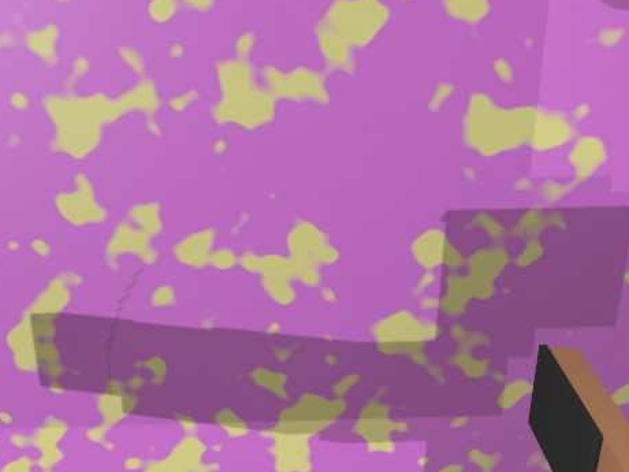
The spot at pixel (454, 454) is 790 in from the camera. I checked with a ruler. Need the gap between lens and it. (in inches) Roughly 4.2 in. The 790 in figure must have the wrong number or unit.
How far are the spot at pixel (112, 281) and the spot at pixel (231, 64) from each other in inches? roughly 1.3 in
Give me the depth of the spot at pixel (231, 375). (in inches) roughly 3.9 in
